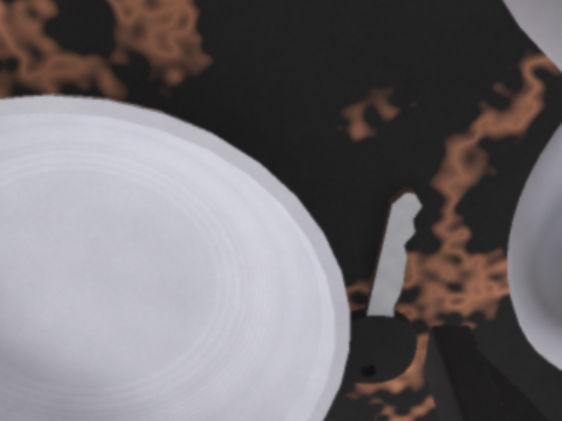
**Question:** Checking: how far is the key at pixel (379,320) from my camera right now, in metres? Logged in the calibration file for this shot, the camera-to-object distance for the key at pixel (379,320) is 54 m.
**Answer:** 54 m can't be right. It looks like about 0.21 m.

